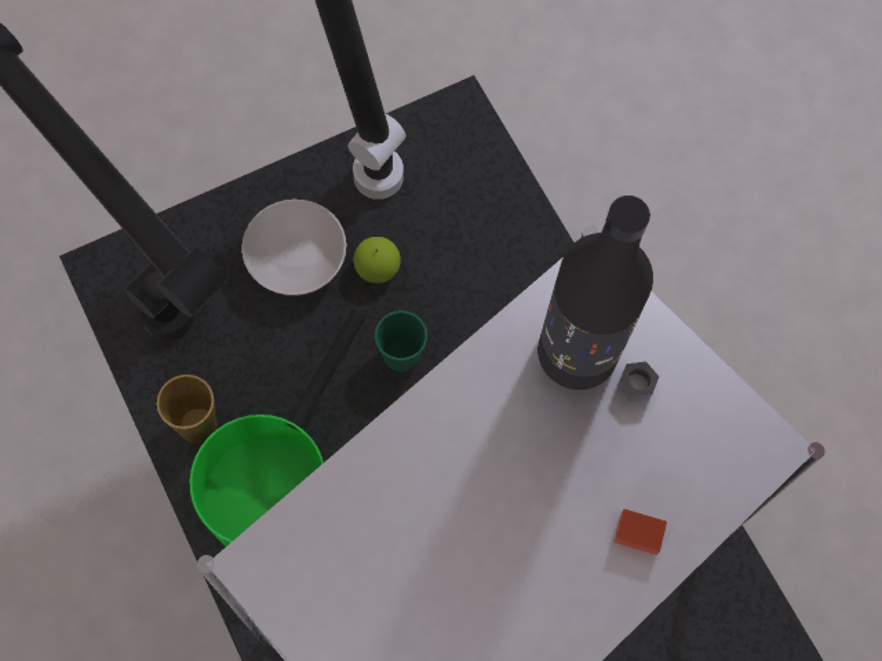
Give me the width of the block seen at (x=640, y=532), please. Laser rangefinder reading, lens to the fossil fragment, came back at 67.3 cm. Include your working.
Depth ≈ 115.2 cm
Endpoints: (617, 525), (662, 538)
Apparent span = √((662 - 617)² + (538 - 525)²) = 47 px
Focal length ≈ 1300 px
Actual span = depth · apparent span / focal length = 115.2 · 47 / 1300 = 4.2 cm
